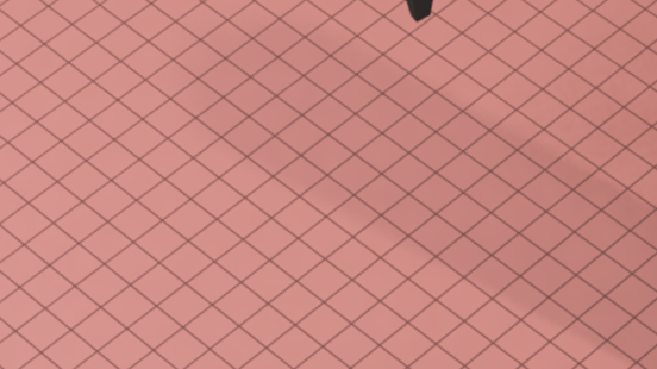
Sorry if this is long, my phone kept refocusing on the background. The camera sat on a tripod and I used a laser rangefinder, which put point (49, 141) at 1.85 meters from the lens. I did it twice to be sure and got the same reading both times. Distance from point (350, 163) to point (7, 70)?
about 0.21 meters
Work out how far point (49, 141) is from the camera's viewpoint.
1.85 meters
